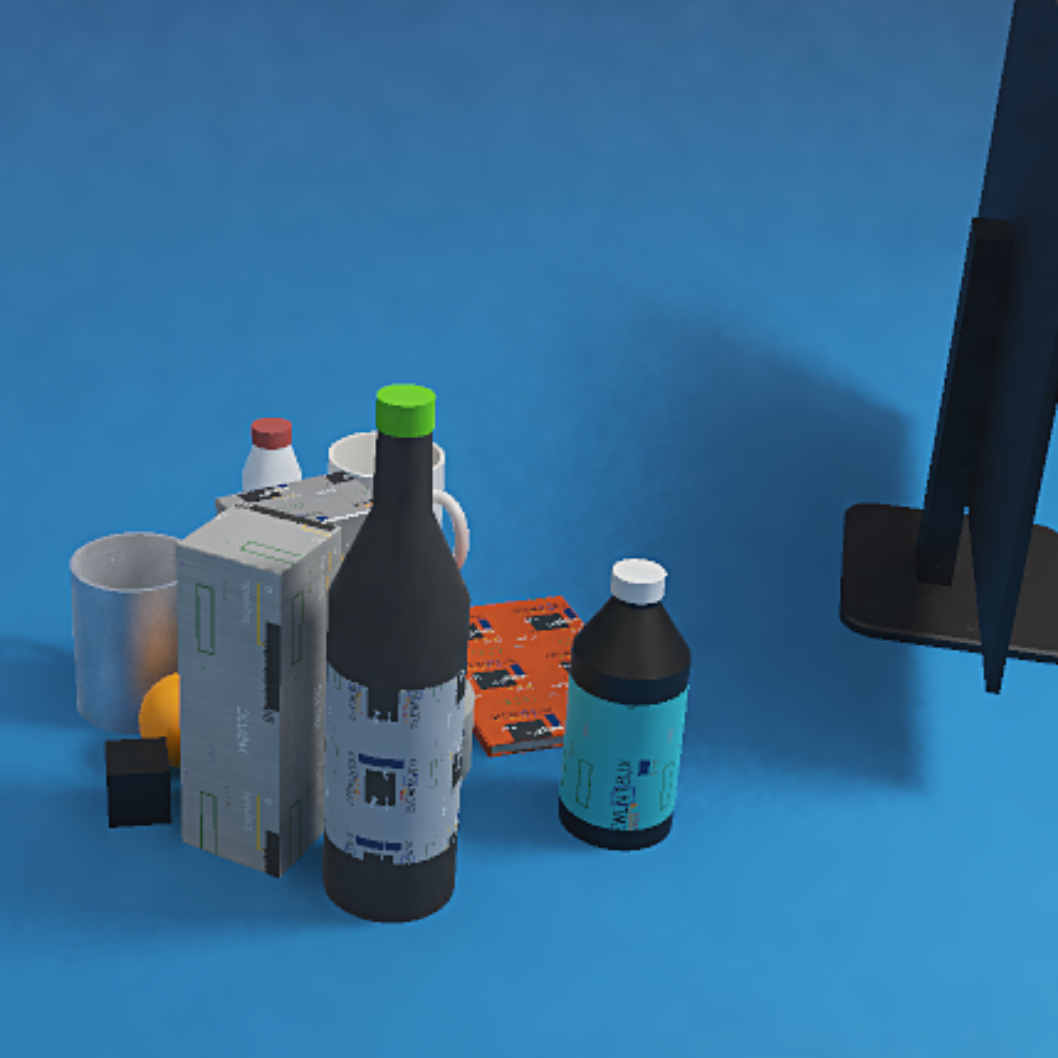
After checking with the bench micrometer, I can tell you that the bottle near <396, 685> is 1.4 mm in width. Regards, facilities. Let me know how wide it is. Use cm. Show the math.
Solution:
1.4 mm can't be right, so I'll go by the picture.
Distance ≈ 93.4 cm
Edges: (326, 652), (464, 655)
Size in pixels = √((464 - 326)² + (655 - 652)²) = 138 px
Focal length ≈ 1770 px
Actual size = distance · size in pixels / focal length = 93.4 · 138 / 1770 = 7.3 cm
